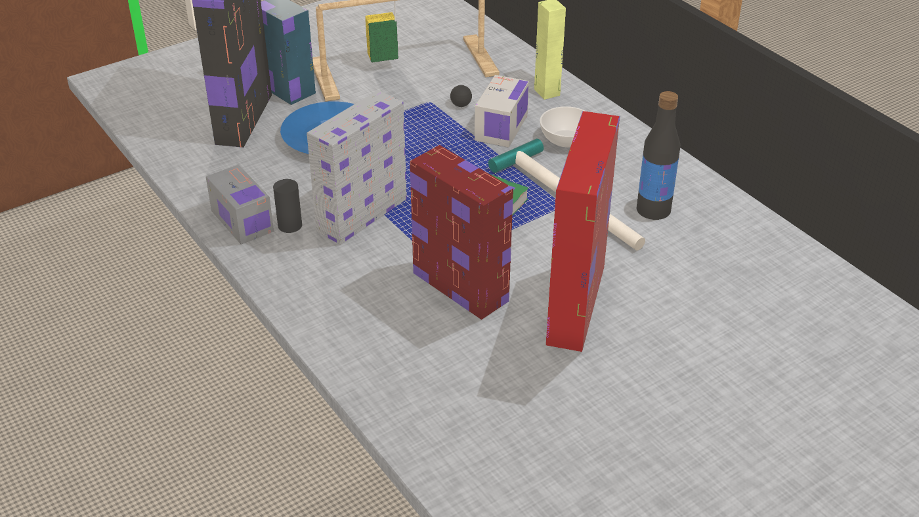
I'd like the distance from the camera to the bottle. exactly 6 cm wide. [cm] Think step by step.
True size ≈ 6.0 cm (from the question)
Endpoints: (643, 153), (678, 157)
Size in pixels = sqrt((678 - 643)^2 + (157 - 153)^2) = 35 px
Focal length ≈ 1180 px
Distance from the camera = focal length * true size / size in pixels = 1180 * 6.0 / 35 = 202.3 cm
